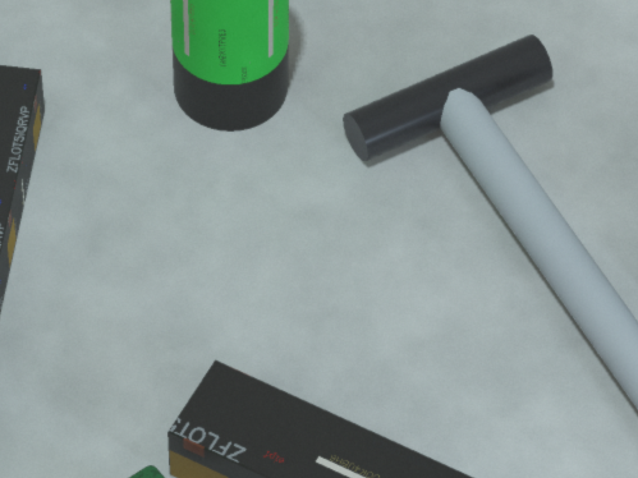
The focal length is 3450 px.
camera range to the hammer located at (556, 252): 1.72 metres
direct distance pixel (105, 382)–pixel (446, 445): 0.17 metres
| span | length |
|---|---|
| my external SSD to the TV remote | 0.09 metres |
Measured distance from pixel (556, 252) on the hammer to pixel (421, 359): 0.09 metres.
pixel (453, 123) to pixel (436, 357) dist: 0.14 metres
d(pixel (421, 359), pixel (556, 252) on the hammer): 0.09 metres
